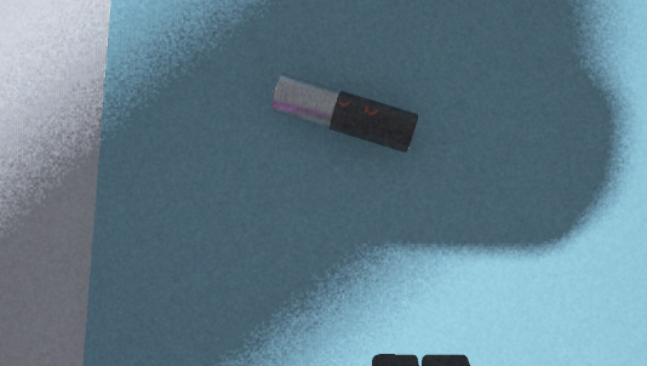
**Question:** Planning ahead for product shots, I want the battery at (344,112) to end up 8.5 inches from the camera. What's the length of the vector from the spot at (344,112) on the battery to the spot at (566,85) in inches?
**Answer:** About 3.1 inches.

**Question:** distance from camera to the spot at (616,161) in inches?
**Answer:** About 7.1 inches.

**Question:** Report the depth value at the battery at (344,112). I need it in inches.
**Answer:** About 6.9 inches.

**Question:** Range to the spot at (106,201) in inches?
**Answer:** About 8.1 inches.

